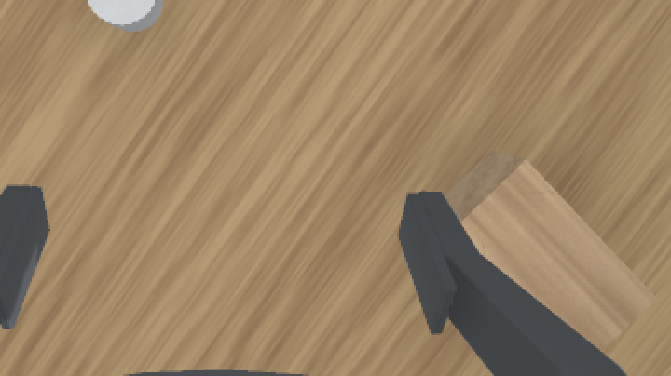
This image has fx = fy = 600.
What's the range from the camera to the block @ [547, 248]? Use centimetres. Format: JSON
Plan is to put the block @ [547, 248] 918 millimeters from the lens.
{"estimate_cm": 19}
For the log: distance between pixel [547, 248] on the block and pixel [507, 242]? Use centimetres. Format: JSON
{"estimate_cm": 1.2}
